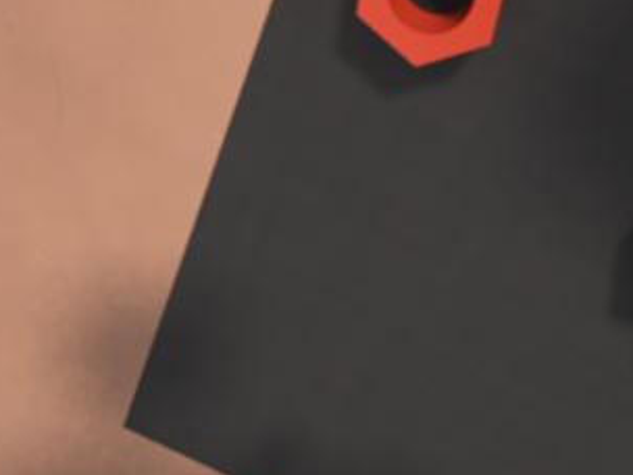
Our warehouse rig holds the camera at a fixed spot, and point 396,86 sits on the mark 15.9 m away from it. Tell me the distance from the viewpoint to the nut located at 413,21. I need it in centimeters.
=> ~14.1 centimetres
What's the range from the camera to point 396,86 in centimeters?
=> It looks closer to 15.9 centimetres, so I'd double-check that 15.9 m.
